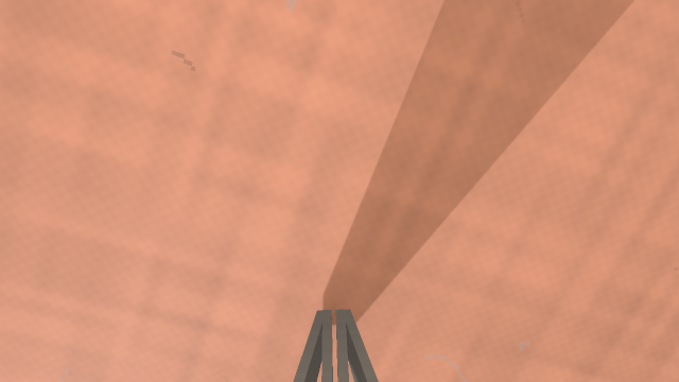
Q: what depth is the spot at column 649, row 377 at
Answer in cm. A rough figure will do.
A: 11
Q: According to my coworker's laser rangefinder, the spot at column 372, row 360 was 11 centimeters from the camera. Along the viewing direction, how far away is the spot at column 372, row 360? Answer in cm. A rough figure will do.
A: 11
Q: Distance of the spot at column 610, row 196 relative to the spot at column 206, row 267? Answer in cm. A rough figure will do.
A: 8
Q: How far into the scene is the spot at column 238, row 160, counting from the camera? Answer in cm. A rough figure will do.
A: 9
